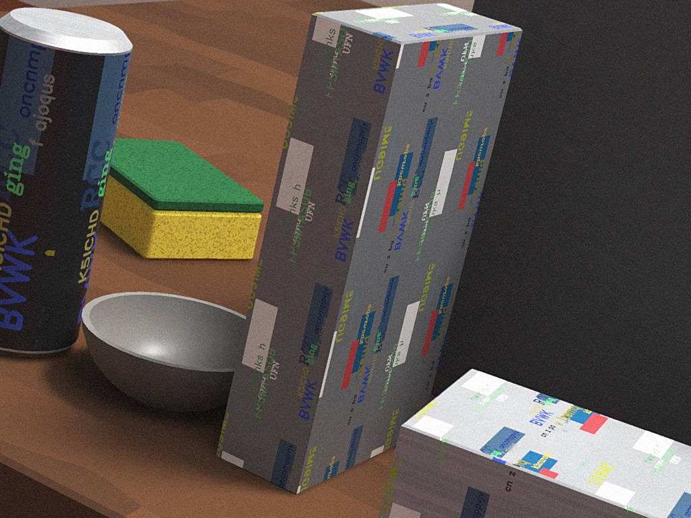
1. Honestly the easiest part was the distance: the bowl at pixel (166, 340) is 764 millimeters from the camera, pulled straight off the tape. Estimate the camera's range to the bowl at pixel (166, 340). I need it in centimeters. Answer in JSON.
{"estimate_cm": 76.4}
